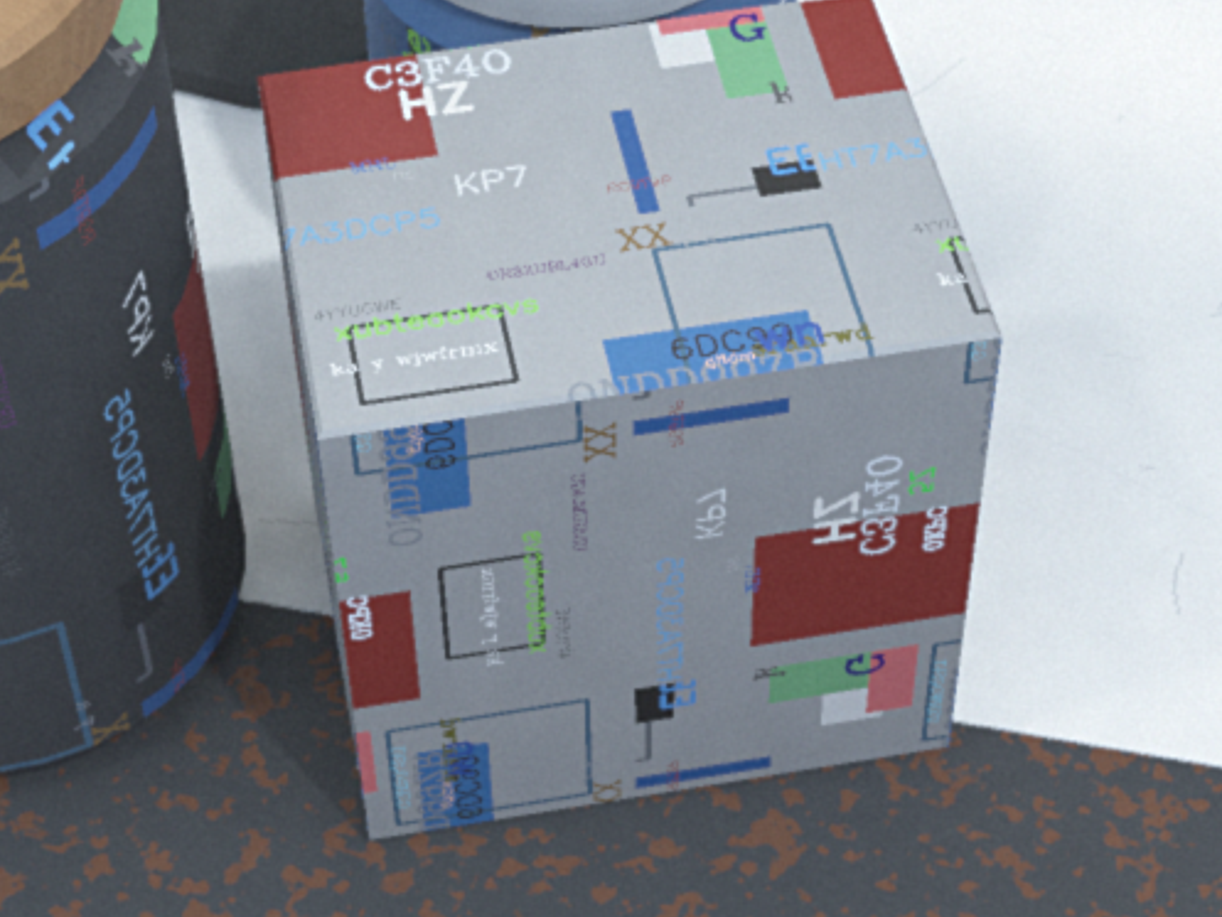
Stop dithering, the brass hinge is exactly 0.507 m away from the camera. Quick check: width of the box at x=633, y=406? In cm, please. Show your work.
Distance from the camera ≈ 40.9 cm
Edge pixels: (311, 458), (997, 360)
Span in the image = √((997 - 311)² + (458 - 360)²) = 693 px
Focal length ≈ 2960 px
Physical span = distance from the camera × span in the image / focal length = 40.9 × 693 / 2960 = 9.6 cm
